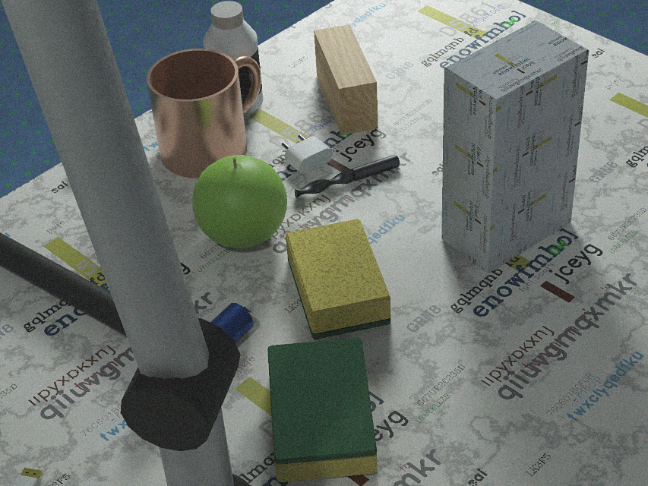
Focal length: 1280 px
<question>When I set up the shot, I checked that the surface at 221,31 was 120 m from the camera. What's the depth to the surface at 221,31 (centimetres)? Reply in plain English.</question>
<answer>About 122.2 centimeters, going by the photo. Is 120 m a typo?</answer>
